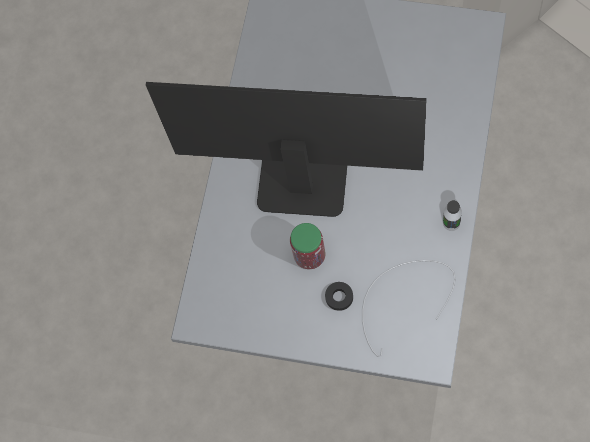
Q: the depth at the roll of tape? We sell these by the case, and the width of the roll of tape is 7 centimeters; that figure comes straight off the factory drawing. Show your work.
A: True size = 7.0 cm (your figure)
Edges: (325, 296), (353, 296)
Apparent size = 353 - 325 = 28 px
Focal length ≈ 1210 px
Depth = focal length * true size / apparent size = 1210 * 7.0 / 28 = 302.5 cm
